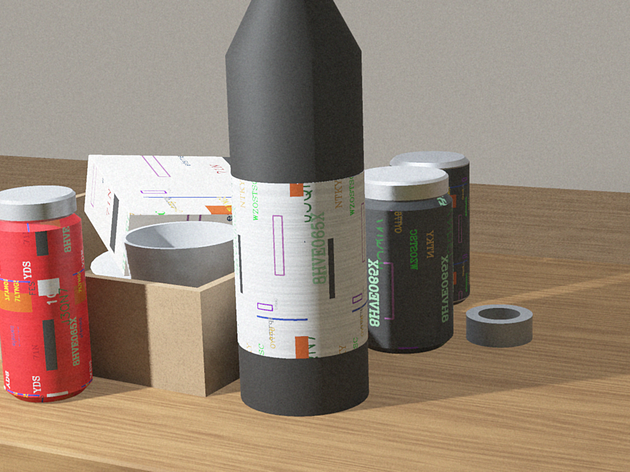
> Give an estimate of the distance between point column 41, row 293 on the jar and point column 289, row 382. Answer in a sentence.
A string stretched from point column 41, row 293 on the jar to point column 289, row 382 would measure 17.6 centimetres.
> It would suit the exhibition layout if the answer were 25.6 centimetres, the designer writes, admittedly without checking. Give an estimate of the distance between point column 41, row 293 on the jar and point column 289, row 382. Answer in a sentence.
Measured point to point, point column 41, row 293 on the jar and point column 289, row 382 are 17.6 centimetres apart.
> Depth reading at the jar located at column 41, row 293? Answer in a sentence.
The jar located at column 41, row 293 has a depth from the camera of 87 centimetres.
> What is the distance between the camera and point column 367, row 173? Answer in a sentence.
The distance between the lens and point column 367, row 173 is 97.9 centimetres.
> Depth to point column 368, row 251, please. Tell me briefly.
Point column 368, row 251 sits 95.9 centimetres from the camera.
